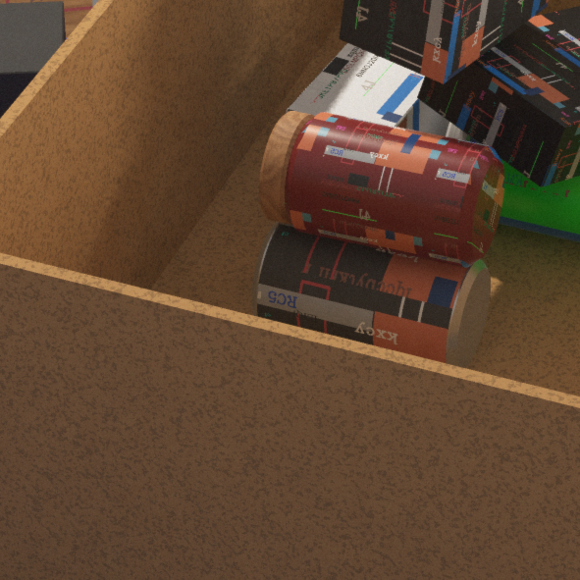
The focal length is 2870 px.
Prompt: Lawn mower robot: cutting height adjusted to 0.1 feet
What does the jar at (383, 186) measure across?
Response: The true width of the jar at (383, 186) is 0.2 feet.

